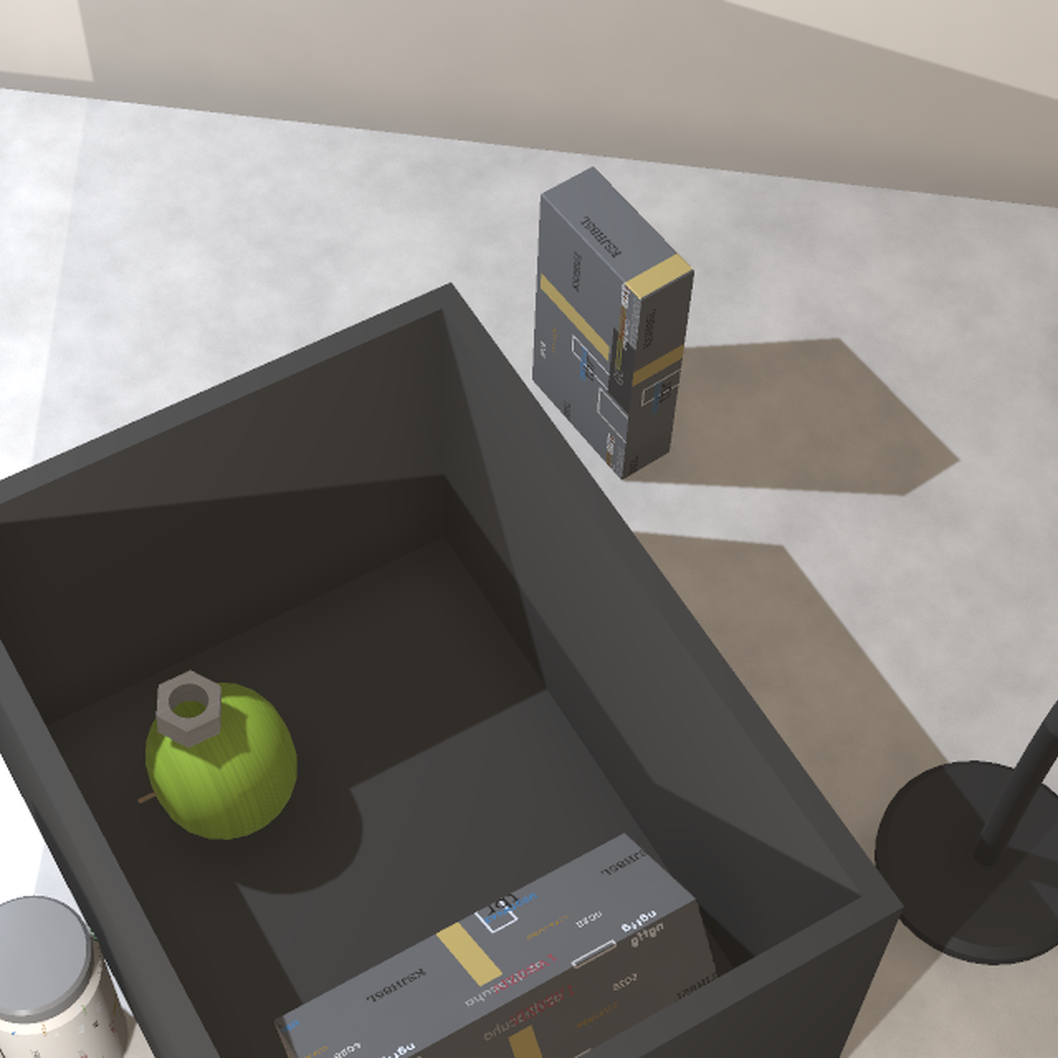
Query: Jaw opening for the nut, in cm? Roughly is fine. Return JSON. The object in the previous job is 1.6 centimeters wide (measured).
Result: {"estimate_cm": 3}
